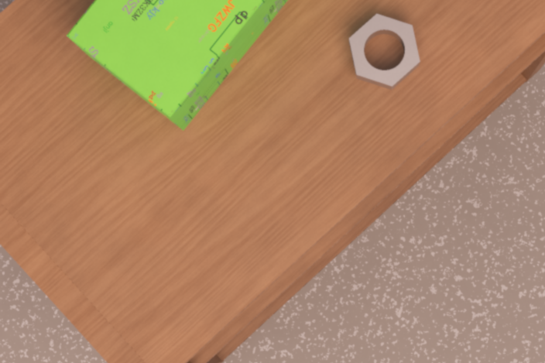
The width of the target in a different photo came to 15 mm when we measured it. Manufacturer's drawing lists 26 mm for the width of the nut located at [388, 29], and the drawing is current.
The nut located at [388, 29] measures 26 mm across.
